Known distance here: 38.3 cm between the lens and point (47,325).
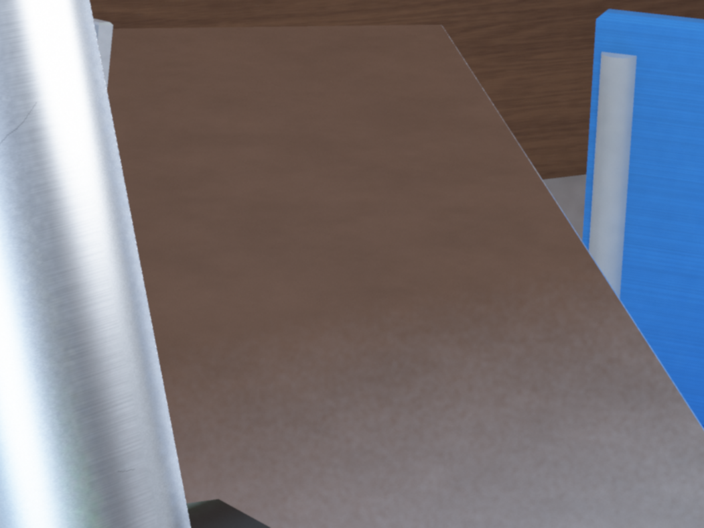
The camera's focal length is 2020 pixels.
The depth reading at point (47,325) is 38.3 cm.
